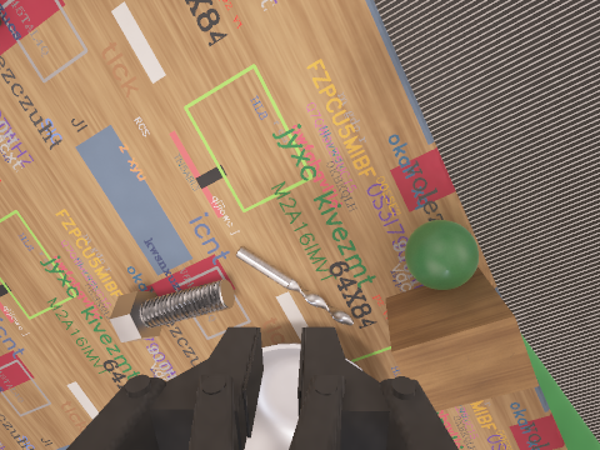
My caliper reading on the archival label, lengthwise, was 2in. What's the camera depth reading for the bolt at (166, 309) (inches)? 9.7
